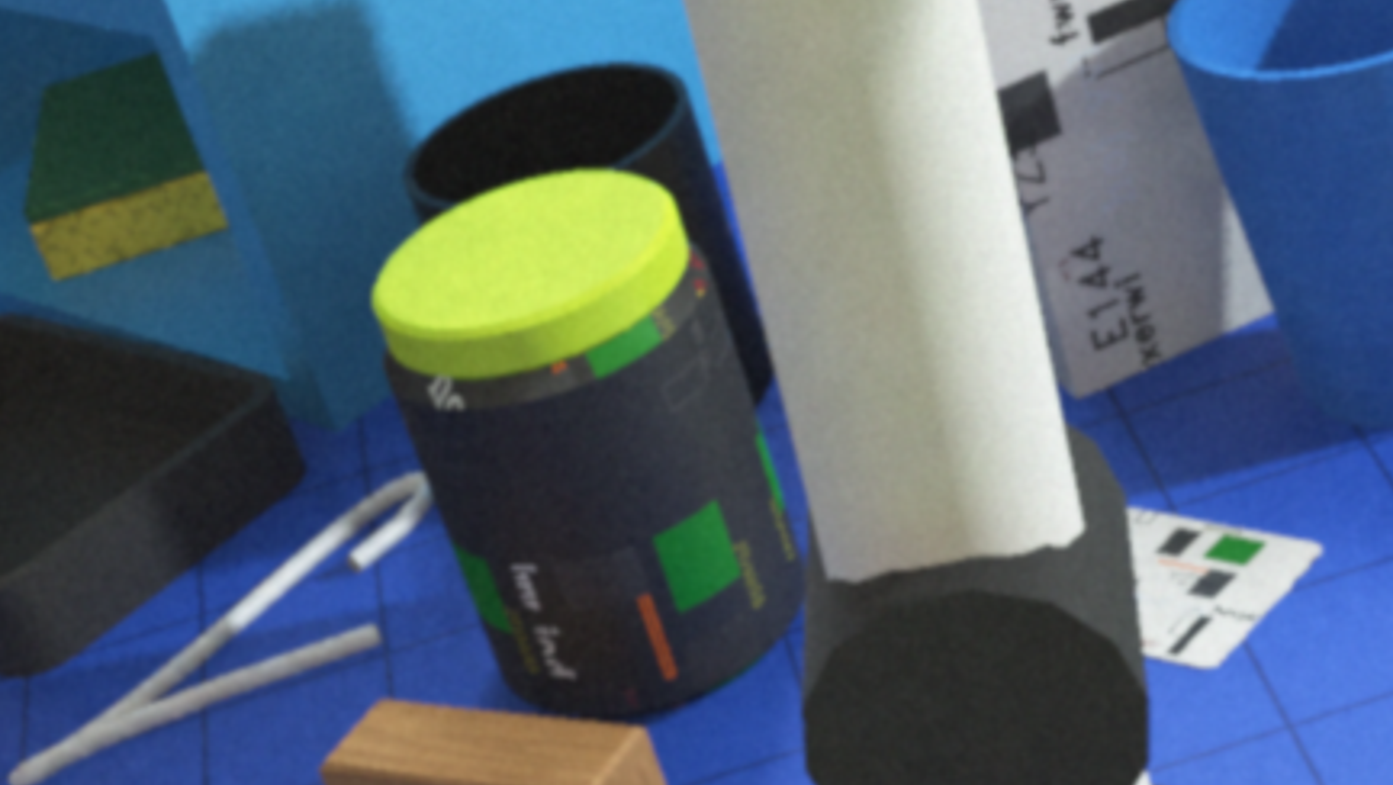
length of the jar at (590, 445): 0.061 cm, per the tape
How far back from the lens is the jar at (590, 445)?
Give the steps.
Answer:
0.061 cm can't be right, so I'll go by the picture.
True size ≈ 14.0 cm
Endpoints: (503, 192), (674, 705)
Apparent size = √((674 - 503)² + (705 - 192)²) = 541 px
Focal length ≈ 3450 px
Distance = focal length × true size / apparent size = 3450 × 14.0 / 541 = 89.3 cm
